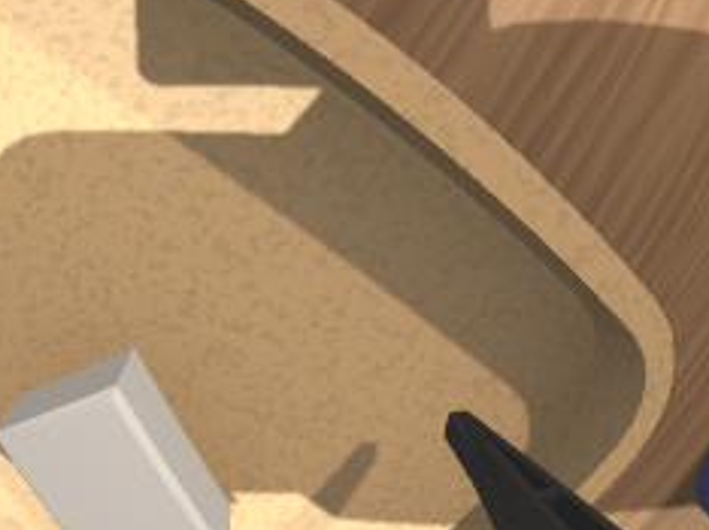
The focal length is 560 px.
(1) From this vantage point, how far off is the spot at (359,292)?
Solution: 10.7 cm.
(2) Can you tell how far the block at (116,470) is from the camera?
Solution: 8.8 cm.
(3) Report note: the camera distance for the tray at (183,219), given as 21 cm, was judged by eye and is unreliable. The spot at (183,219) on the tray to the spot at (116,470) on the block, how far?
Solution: 4.7 cm.
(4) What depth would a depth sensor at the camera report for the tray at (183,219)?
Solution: 9.7 cm.
